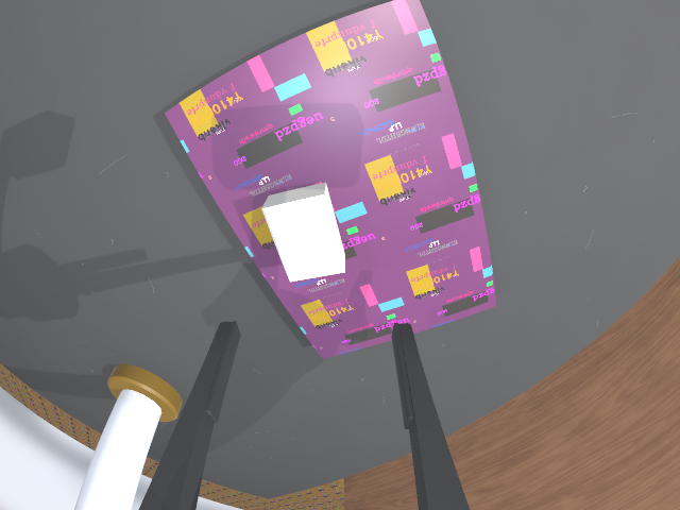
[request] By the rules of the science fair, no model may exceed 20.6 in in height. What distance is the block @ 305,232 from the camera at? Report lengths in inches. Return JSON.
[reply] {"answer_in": 5.8}
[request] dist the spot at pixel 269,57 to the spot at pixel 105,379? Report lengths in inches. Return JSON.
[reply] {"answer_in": 15.6}
